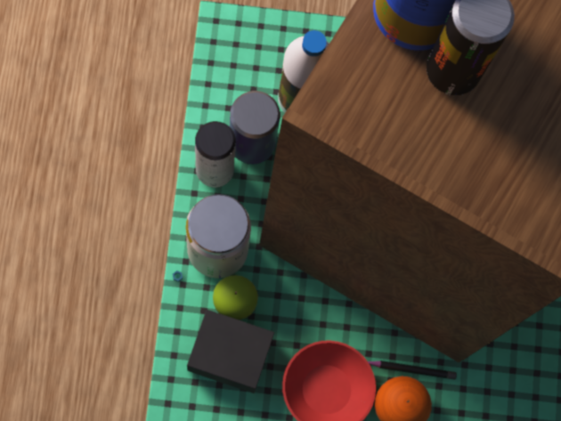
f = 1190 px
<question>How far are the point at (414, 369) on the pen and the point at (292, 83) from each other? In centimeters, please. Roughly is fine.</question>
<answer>From the point at (414, 369) on the pen to the point at (292, 83) it is 41 centimeters.</answer>
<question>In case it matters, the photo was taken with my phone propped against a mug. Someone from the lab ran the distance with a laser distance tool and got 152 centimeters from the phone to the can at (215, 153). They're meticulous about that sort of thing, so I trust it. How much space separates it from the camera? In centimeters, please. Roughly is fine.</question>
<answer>The can at (215, 153) is at a depth of 152 centimeters.</answer>
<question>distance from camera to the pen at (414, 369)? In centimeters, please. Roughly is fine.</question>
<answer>The range from the camera to the pen at (414, 369) is 159 centimeters.</answer>
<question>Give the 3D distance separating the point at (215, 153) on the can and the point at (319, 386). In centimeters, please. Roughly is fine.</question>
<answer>The vector from the point at (215, 153) on the can to the point at (319, 386) has a length of 34 centimeters.</answer>
